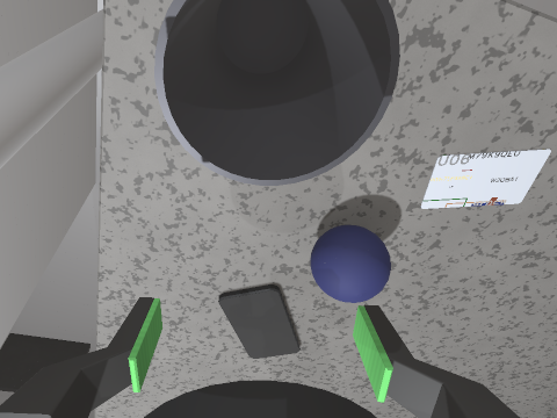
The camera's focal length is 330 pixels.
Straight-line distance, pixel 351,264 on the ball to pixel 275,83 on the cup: 15 cm.
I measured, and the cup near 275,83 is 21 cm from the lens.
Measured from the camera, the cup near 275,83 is 21 cm away.
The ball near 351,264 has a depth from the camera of 27 cm.
